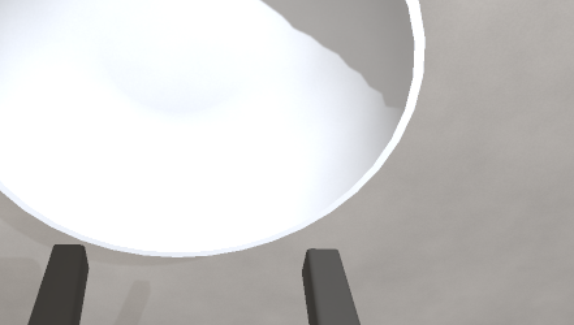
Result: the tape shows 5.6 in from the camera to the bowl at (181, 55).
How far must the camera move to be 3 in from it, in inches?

2.6 in.

